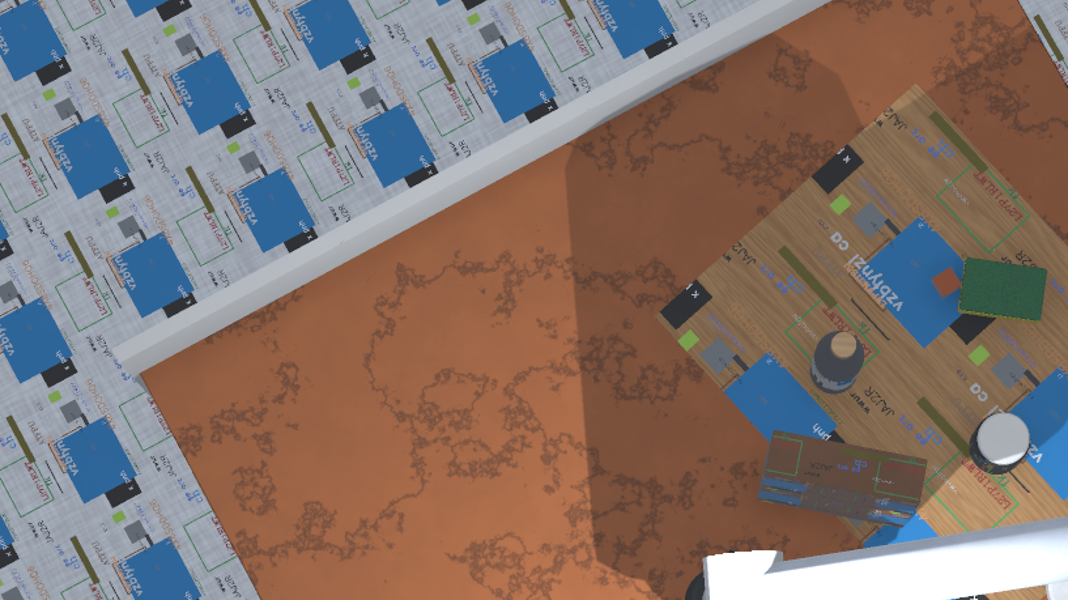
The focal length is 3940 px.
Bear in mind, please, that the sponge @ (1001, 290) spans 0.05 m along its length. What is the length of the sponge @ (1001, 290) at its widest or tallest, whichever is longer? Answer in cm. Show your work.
True size ≈ 5.0 cm (as stated)
Answer: 5.0 cm
